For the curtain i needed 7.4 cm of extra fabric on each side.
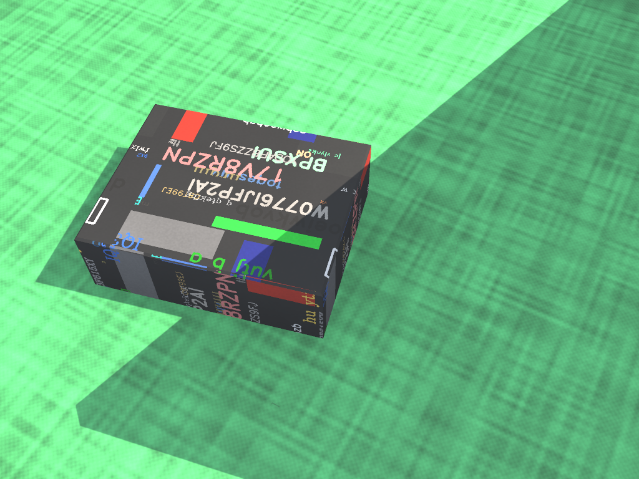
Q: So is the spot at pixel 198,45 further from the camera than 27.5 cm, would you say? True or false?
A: True
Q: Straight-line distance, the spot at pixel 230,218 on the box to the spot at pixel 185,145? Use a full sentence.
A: Between the spot at pixel 230,218 on the box and the spot at pixel 185,145, the distance is 3.8 cm.
